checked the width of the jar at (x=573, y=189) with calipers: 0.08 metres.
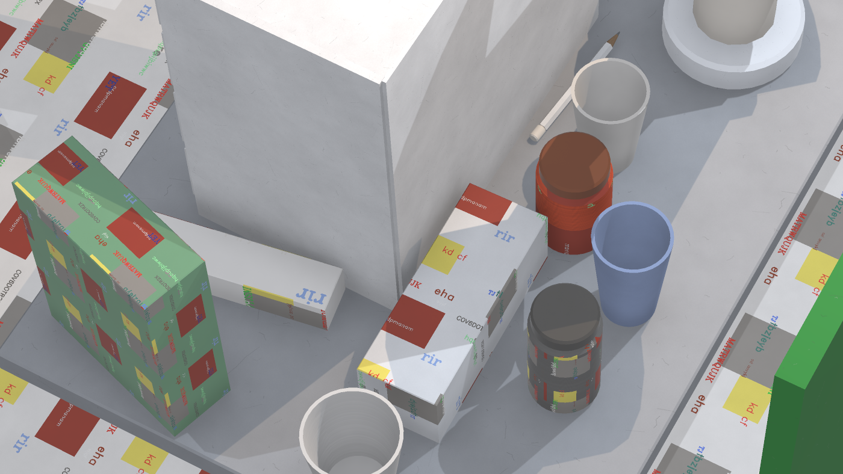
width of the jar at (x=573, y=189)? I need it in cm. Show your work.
True size = 8.0 cm (as stated)
There's nothing to calculate: the width is 8.0 cm.
